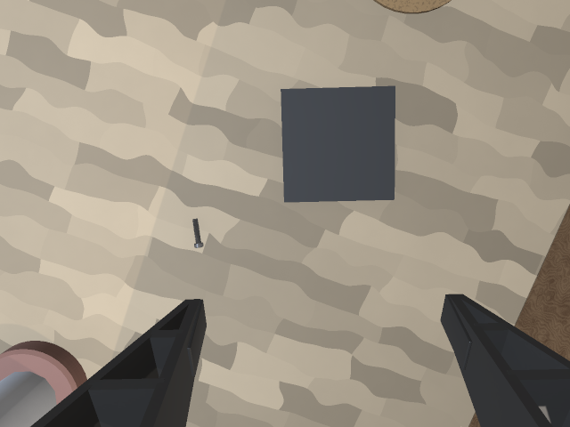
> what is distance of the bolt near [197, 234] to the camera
368 millimetres
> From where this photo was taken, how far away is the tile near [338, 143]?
355 millimetres
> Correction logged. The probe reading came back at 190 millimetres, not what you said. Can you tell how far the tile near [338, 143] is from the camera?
190 millimetres
